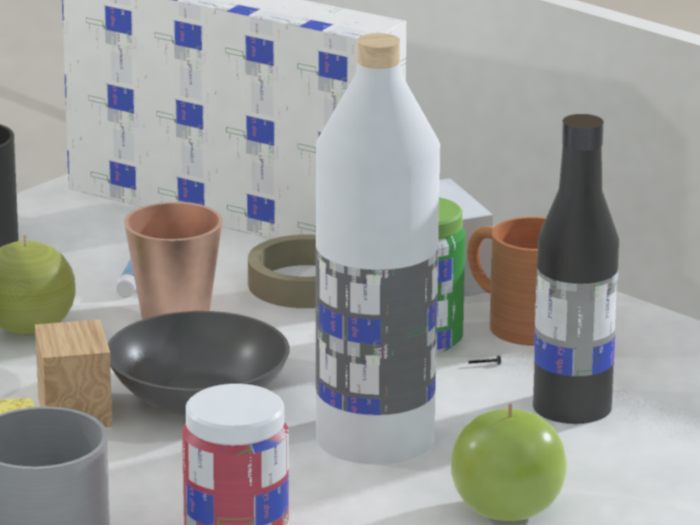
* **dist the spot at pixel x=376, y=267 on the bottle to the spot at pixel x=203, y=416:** 19 centimeters
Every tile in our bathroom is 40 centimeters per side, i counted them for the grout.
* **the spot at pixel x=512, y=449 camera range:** 210 centimeters
